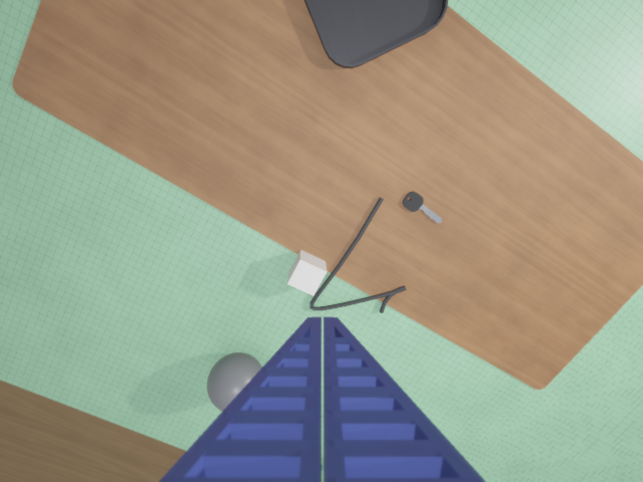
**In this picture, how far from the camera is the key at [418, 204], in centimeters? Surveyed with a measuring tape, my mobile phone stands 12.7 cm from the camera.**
39.4 cm

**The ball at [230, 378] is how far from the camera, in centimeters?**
39.2 cm

